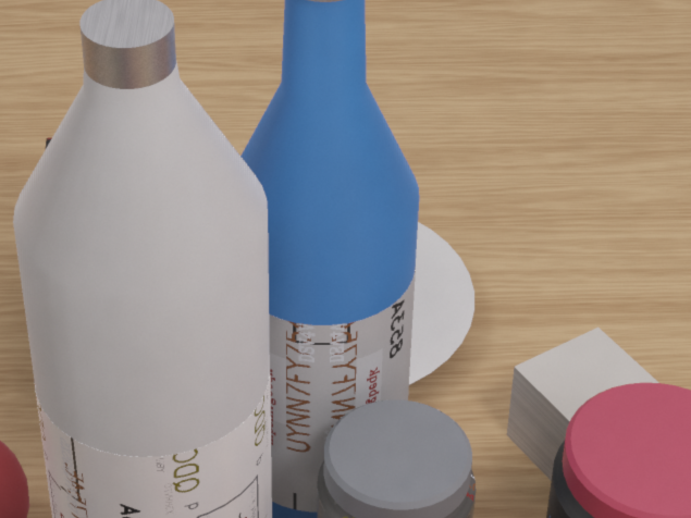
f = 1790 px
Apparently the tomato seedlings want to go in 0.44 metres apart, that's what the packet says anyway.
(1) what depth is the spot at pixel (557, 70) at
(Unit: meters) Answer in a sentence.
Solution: The distance from the camera to the spot at pixel (557, 70) is 1.089 metres.
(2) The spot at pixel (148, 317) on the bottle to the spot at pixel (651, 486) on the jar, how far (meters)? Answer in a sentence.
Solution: Going straight from the spot at pixel (148, 317) on the bottle to the spot at pixel (651, 486) on the jar covers 0.204 metres.
